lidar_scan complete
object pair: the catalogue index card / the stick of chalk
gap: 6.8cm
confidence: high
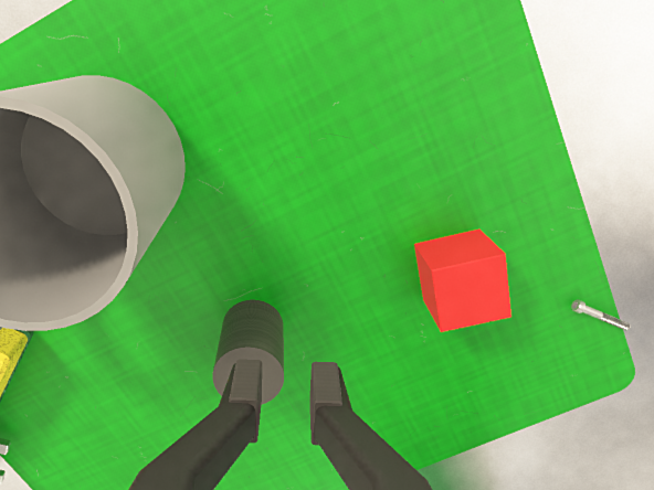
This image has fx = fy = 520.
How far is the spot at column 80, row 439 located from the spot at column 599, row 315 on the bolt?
It's about 27.7cm.
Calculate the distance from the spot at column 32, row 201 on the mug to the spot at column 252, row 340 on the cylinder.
About 11.2cm.
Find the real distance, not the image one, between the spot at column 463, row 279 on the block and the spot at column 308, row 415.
My estimate is 11.8cm.
